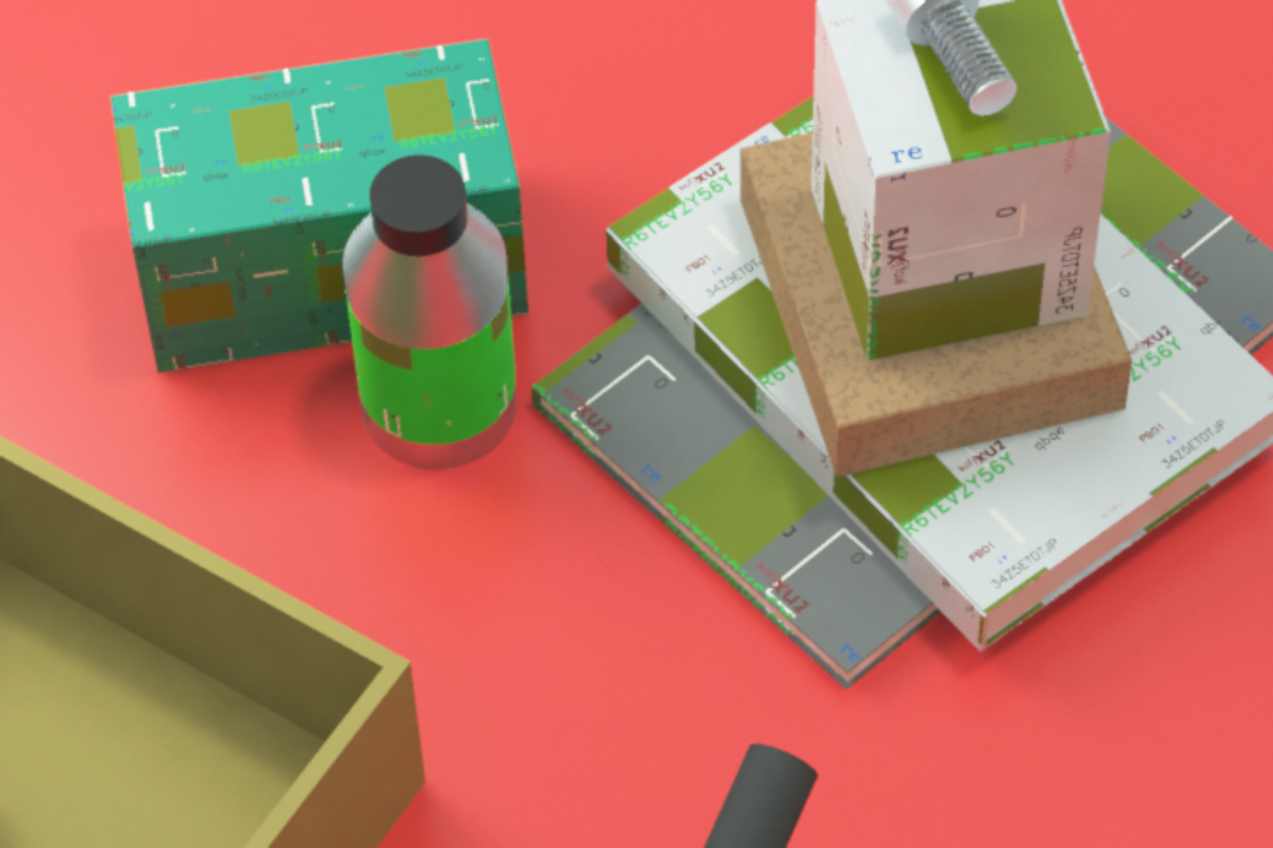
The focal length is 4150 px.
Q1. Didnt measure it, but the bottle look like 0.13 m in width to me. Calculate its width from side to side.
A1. About 0.05 m

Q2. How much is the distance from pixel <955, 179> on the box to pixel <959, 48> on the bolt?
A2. About 0.04 m

